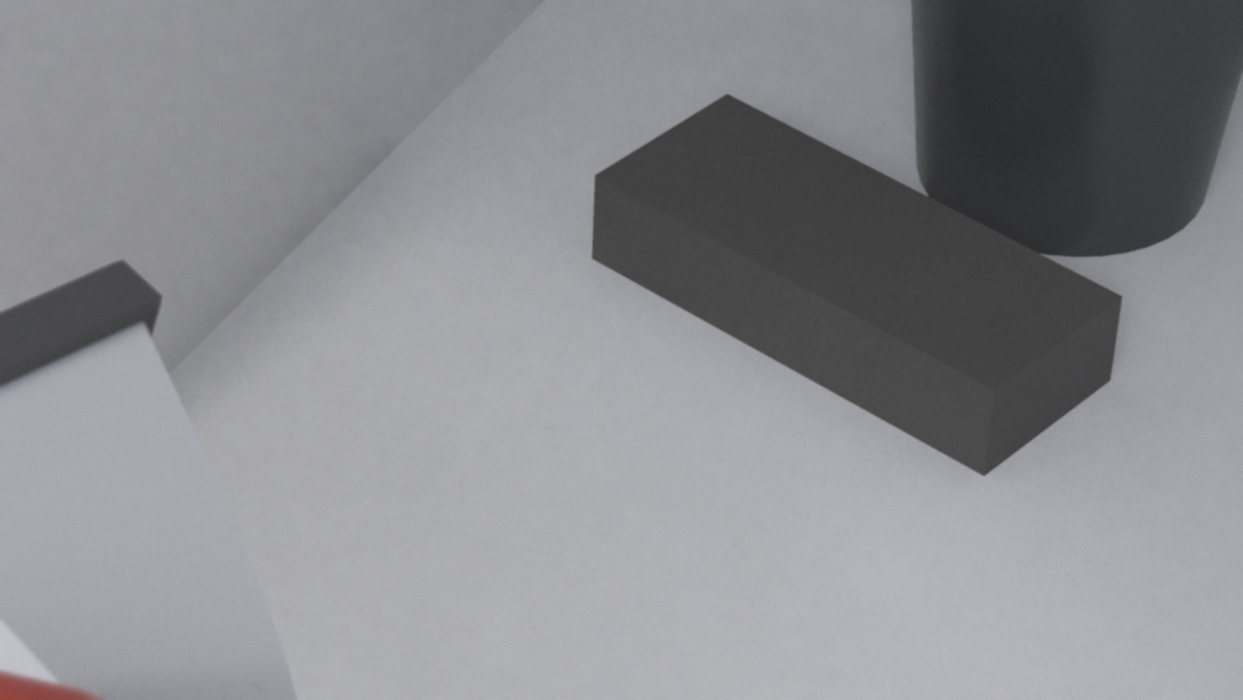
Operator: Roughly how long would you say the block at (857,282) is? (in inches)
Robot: 3.9 inches
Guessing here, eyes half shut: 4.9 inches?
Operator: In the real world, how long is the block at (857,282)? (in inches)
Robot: 3.9 inches
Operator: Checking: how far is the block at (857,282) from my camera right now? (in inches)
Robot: 27.1 inches
